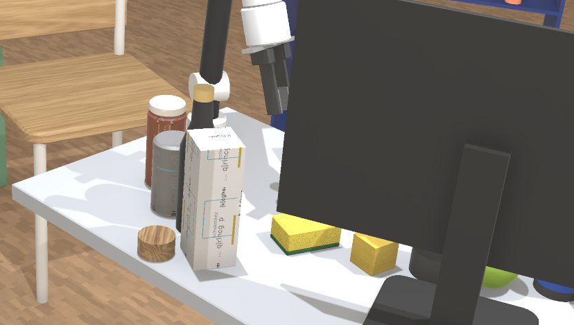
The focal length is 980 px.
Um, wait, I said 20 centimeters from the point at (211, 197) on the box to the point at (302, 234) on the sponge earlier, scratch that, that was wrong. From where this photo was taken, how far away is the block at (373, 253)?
140.2 centimeters
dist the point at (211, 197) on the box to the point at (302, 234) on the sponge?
17.1 centimeters
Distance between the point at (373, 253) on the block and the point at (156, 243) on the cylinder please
31.1 centimeters
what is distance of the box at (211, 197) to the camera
134 centimeters
